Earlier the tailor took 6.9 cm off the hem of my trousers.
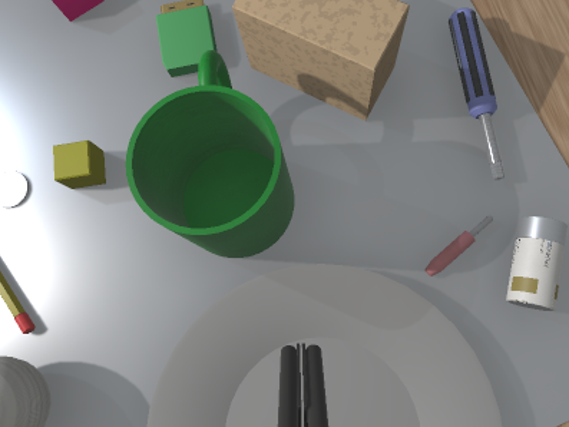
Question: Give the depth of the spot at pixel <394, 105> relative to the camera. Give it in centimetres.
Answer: 32.5 cm

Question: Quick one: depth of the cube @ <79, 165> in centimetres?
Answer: 31.1 cm

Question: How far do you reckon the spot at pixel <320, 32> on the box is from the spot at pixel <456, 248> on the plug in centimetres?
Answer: 14.8 cm

